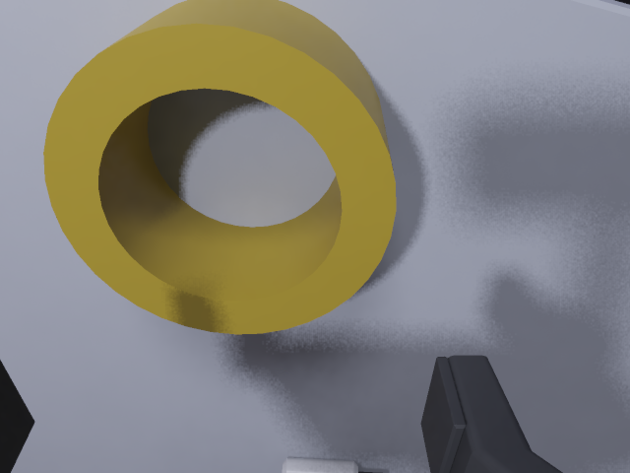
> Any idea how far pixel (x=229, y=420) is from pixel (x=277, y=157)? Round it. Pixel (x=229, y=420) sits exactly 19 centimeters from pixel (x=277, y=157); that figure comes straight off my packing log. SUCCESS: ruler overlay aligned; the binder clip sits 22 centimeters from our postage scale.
19 centimeters
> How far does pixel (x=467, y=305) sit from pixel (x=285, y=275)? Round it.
11 centimeters
